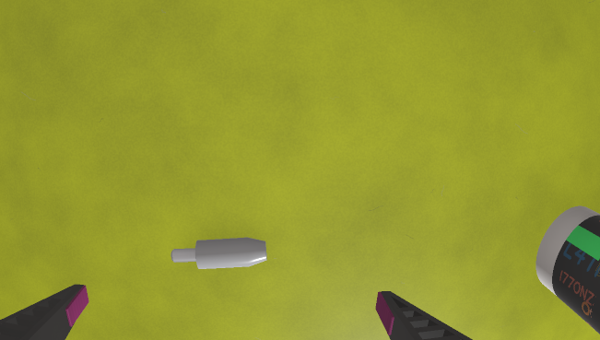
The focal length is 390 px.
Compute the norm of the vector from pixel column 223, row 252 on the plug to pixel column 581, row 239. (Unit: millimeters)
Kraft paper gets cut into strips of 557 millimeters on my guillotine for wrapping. 159 millimeters
